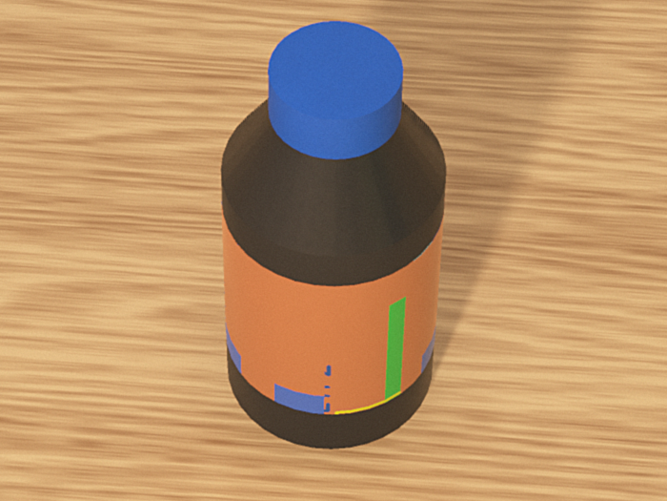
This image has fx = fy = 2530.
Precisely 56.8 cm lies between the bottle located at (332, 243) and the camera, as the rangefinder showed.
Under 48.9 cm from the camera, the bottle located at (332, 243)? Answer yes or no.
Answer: No.
